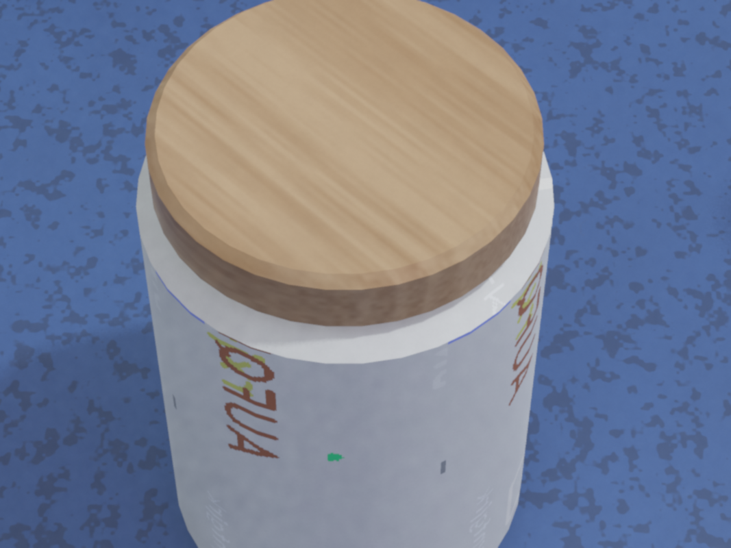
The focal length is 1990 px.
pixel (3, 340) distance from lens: 0.495m.
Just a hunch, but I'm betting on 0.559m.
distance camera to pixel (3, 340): 0.495m.
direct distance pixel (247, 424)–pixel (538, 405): 0.117m.
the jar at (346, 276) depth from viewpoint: 0.35m.
